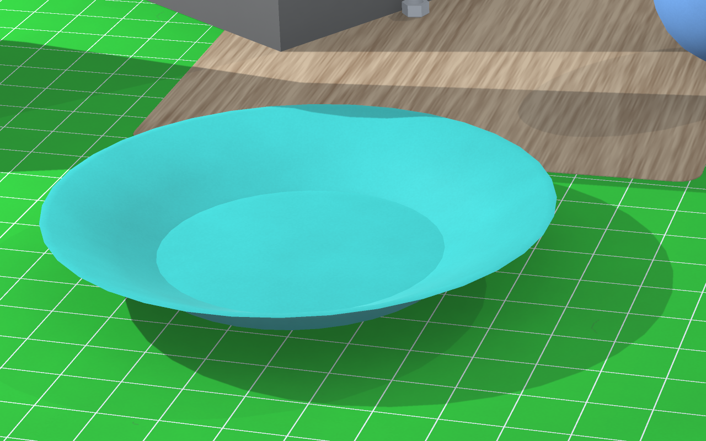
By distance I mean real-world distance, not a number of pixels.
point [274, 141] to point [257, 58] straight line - 5 inches
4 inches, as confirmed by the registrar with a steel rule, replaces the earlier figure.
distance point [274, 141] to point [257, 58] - 4 inches
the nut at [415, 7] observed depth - 35 inches
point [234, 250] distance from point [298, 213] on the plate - 1 inch
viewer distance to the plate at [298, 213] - 29 inches
